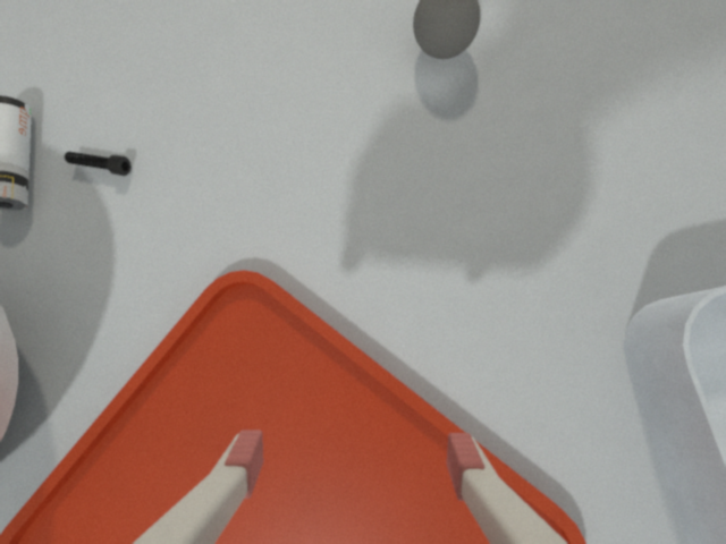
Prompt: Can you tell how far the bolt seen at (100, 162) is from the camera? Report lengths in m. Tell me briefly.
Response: The bolt seen at (100, 162) sits 0.24 m from the camera.

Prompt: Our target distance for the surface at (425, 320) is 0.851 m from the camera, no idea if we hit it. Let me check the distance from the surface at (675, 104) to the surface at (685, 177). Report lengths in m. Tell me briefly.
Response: Between the surface at (675, 104) and the surface at (685, 177), the distance is 0.047 m.

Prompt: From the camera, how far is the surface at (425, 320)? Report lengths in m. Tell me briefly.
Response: The distance between the lens and the surface at (425, 320) is 0.215 m.

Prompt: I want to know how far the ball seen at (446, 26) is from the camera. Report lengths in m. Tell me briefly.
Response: The distance between the lens and the ball seen at (446, 26) is 0.216 m.

